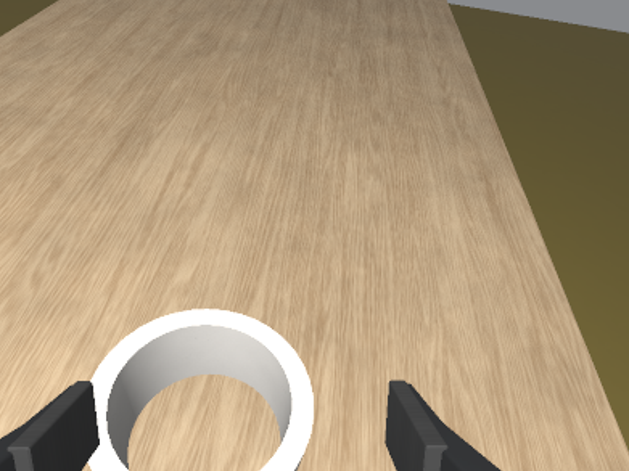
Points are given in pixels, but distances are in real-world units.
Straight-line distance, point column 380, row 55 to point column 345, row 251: 397 millimetres.
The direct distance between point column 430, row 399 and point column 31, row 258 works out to 268 millimetres.
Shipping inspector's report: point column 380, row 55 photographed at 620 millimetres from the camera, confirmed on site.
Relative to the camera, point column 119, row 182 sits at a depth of 338 millimetres.
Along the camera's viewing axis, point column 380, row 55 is 620 millimetres out.
